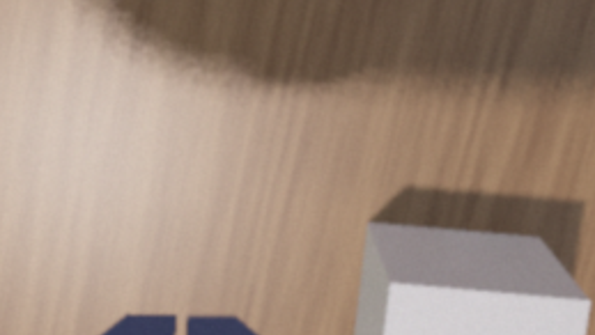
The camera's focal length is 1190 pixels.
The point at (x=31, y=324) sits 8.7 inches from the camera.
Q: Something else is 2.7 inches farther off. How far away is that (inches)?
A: 11.4 inches
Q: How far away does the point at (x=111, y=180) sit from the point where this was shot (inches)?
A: Around 8.4 inches
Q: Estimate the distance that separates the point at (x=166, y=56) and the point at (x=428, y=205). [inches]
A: Around 2.1 inches
